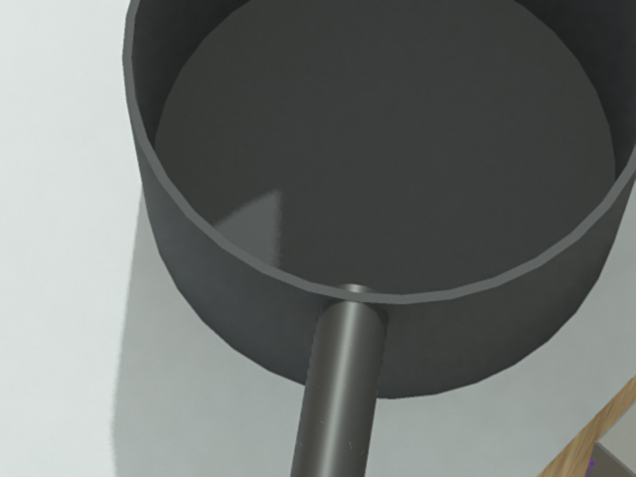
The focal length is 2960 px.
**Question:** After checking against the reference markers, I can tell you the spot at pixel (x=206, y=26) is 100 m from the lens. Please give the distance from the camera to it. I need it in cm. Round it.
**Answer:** Roughly 103 centimetres. The 100 m figure must have the wrong number or unit.

